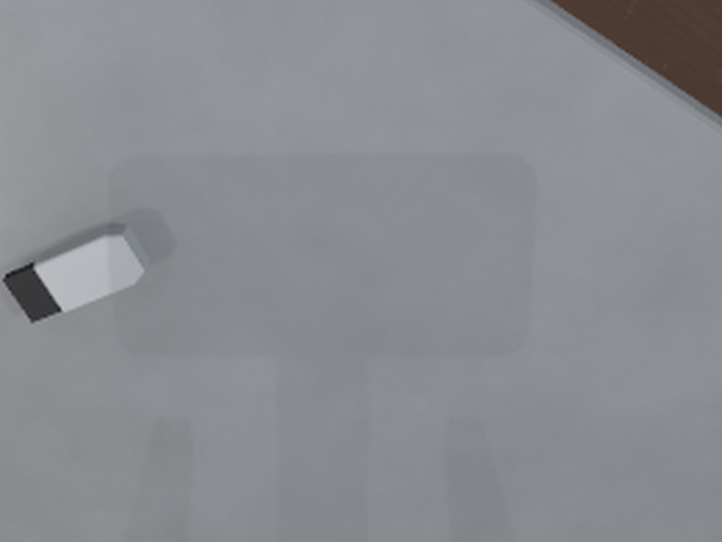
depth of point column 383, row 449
about 452 mm
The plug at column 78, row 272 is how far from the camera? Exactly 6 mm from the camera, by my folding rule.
6 mm can't be right. It looks like about 391 mm.
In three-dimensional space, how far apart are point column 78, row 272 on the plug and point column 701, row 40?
about 1029 mm
